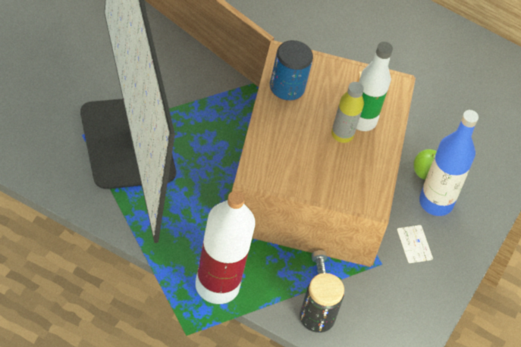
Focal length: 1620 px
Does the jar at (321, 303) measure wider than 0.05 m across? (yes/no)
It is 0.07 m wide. Yes
